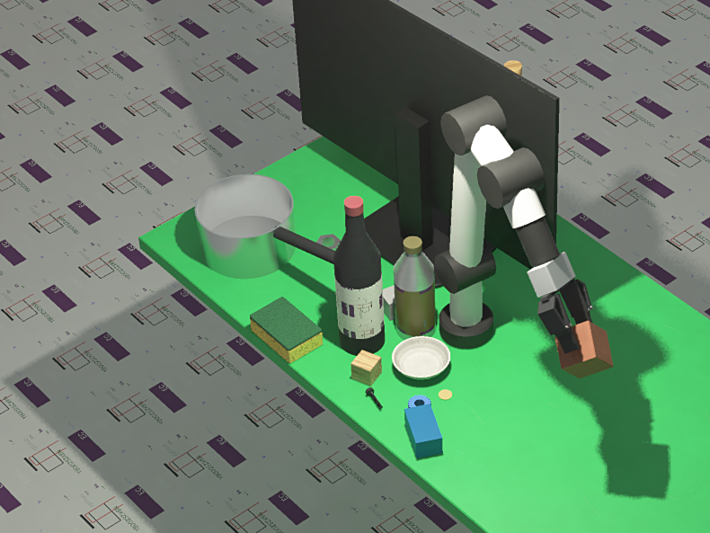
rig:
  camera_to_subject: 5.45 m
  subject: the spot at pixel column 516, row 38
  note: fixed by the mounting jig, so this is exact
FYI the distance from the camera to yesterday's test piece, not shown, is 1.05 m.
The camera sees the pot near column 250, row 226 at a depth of 3.86 m.
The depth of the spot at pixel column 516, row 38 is 5.45 m.
